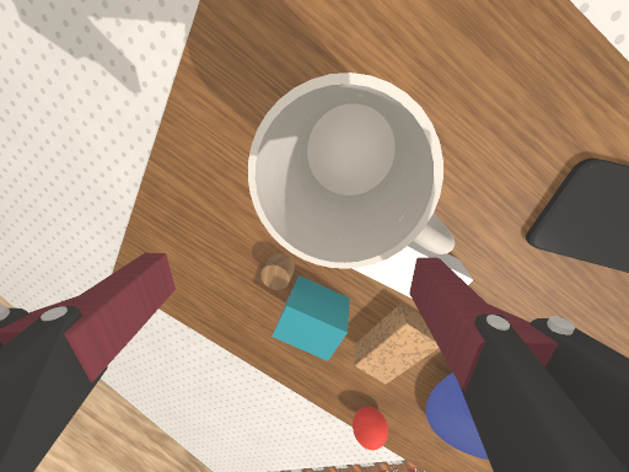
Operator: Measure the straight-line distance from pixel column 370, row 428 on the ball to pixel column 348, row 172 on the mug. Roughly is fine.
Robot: 0.29 m
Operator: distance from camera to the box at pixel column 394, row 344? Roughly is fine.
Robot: 0.23 m
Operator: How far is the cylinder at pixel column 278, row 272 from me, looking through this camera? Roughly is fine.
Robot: 0.22 m
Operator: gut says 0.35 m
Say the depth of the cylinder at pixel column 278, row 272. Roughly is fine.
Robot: 0.22 m
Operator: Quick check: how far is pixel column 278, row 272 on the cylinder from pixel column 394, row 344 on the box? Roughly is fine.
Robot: 0.13 m
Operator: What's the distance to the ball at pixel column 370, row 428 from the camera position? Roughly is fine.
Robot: 0.28 m
